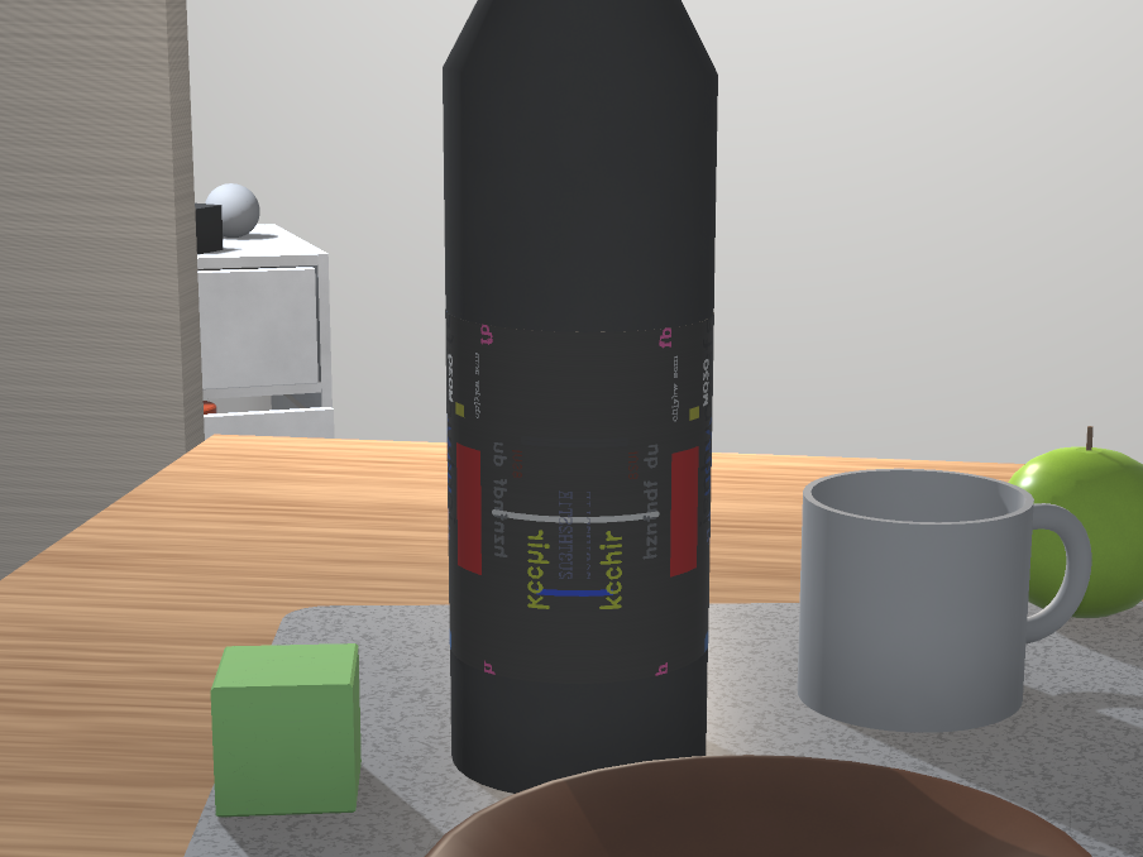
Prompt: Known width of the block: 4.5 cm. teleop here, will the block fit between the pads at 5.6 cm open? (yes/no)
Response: yes

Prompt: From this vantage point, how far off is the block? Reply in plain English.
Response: 67.1 cm from the camera.

